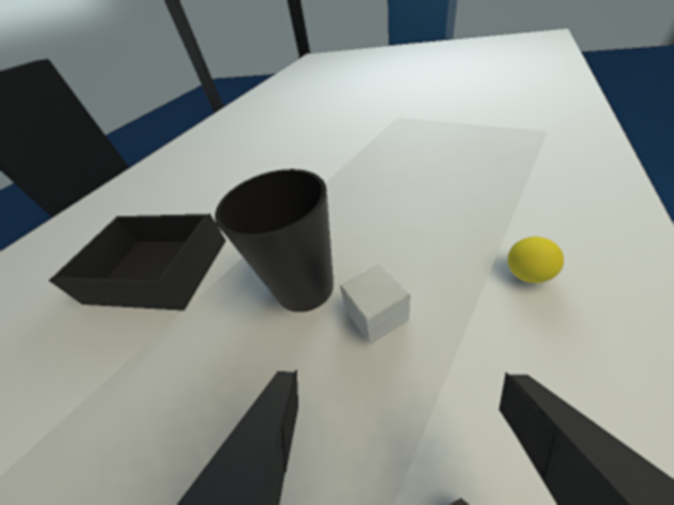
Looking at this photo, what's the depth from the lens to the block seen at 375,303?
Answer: roughly 18.4 cm
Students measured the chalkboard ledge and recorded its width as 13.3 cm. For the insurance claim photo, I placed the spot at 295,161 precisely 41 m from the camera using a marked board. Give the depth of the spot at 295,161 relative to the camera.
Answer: That 41 m doesn't fit this picture. I'd estimate 41.4 cm.
